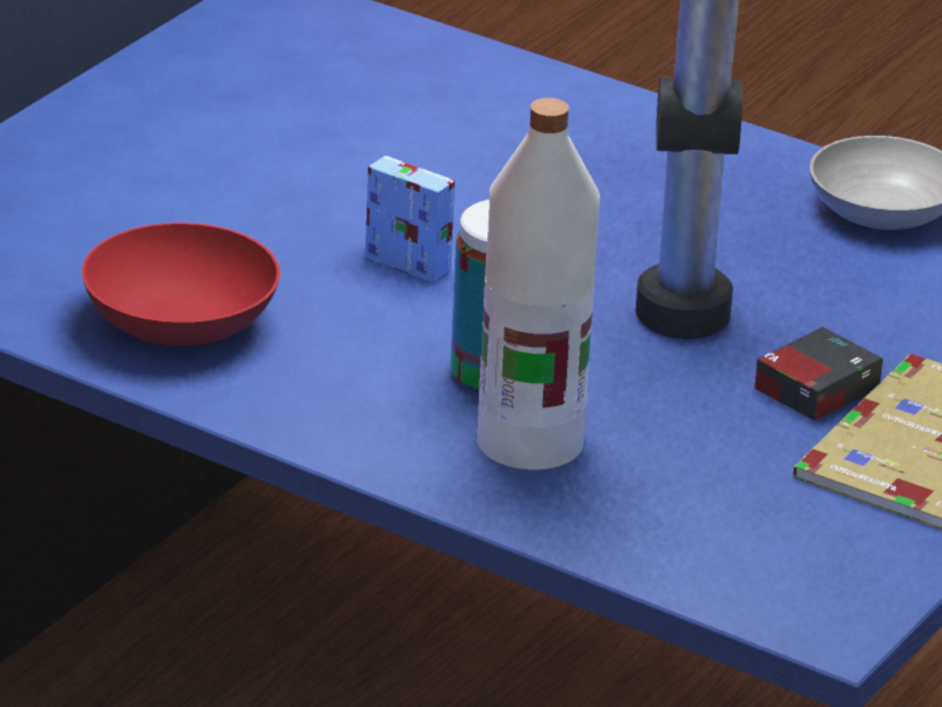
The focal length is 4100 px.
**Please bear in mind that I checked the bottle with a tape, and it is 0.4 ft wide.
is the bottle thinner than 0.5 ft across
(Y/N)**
Y

